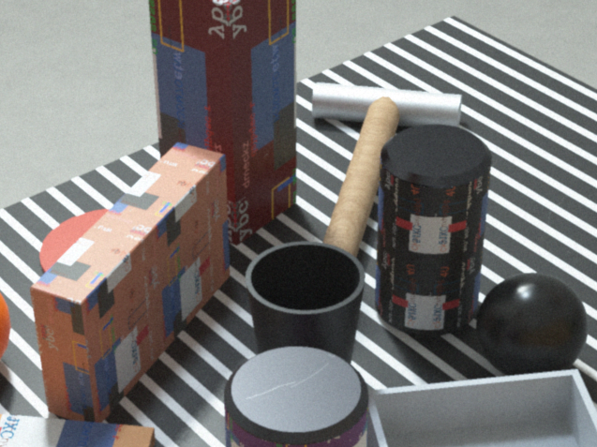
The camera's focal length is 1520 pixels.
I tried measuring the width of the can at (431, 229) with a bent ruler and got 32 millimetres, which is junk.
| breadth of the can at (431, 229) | 64 millimetres |
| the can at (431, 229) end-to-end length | 133 millimetres |
